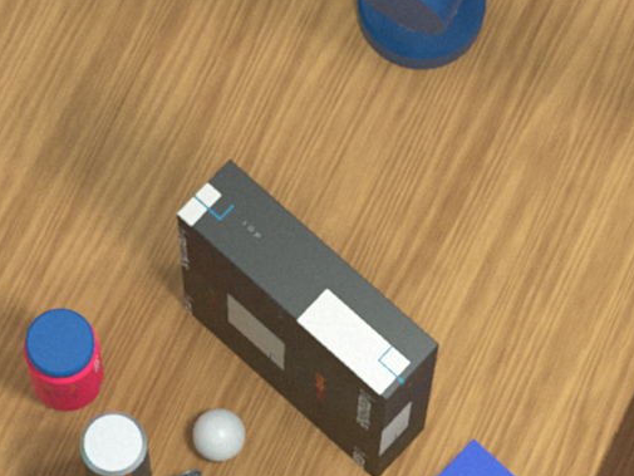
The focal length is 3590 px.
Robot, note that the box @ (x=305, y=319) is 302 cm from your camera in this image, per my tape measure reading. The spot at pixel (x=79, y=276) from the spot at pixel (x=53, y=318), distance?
roughly 16 cm
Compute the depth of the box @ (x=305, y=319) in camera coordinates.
302 cm
